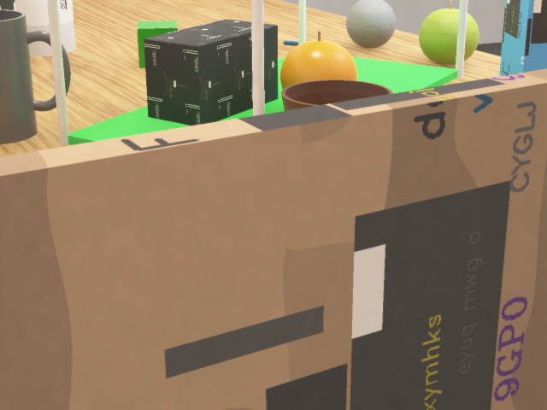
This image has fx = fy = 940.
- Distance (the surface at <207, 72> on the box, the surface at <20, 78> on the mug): 0.172 m
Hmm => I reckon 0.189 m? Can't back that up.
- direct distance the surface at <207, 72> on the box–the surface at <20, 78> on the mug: 0.172 m
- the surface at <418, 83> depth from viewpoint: 1.052 m
